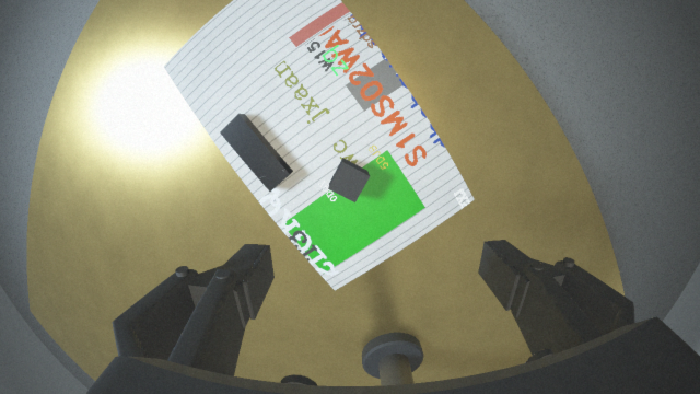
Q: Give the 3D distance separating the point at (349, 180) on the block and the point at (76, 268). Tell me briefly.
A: It's about 54 centimetres.
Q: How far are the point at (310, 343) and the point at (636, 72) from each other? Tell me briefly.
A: Close to 223.1 centimetres.
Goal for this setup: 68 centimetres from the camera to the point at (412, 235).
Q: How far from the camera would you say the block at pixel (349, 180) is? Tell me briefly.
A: 26.2 centimetres.
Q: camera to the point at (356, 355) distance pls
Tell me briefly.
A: Approximately 36.6 centimetres.
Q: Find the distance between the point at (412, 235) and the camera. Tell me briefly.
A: I'd estimate 31.1 centimetres.
